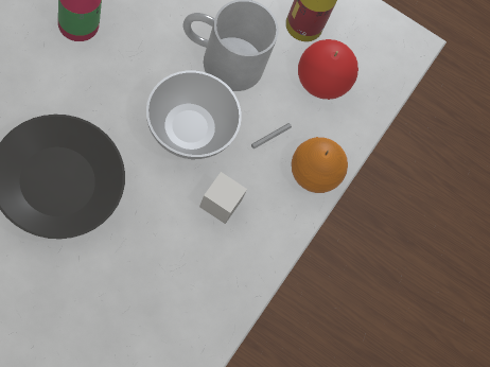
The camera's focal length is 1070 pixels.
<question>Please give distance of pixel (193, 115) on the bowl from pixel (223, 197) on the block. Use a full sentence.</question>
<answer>The straight-line distance between pixel (193, 115) on the bowl and pixel (223, 197) on the block is 0.13 metres.</answer>
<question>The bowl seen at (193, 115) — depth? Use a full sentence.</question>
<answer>The z-distance from the camera to the bowl seen at (193, 115) is 1.33 metres.</answer>
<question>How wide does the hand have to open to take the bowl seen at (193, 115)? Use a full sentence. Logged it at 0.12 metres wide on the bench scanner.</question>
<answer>The bowl seen at (193, 115) has a width of 0.12 metres.</answer>
